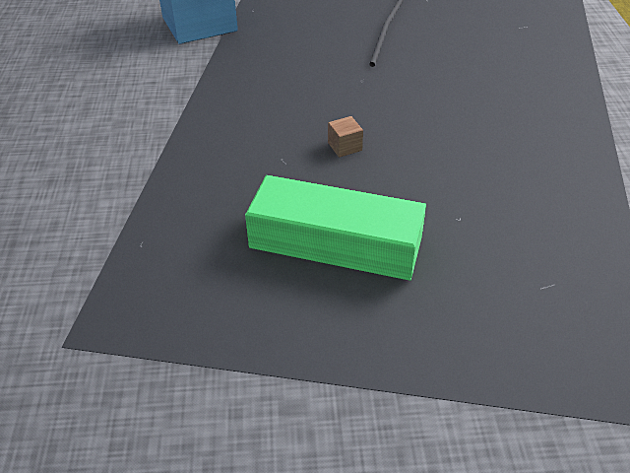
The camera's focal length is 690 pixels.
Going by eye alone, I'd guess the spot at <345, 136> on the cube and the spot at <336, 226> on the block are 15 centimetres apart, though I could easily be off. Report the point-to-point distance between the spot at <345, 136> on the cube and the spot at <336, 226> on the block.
11.5 centimetres
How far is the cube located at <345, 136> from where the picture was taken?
53 centimetres
